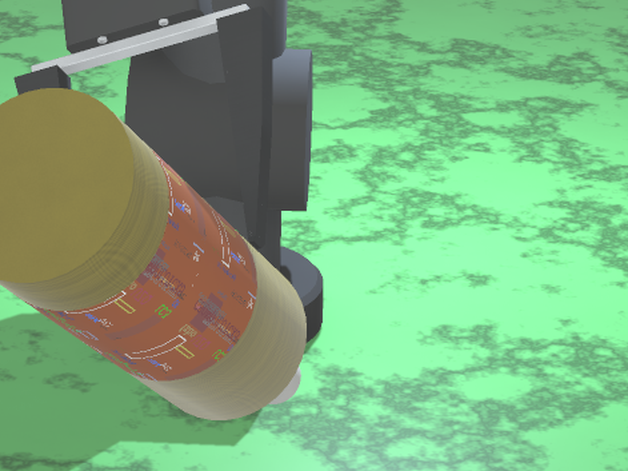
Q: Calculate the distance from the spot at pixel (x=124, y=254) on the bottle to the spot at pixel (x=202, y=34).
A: around 0.22 m
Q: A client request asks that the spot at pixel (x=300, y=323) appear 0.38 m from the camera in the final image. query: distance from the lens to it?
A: around 1.08 m
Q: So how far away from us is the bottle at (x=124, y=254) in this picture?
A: around 0.89 m
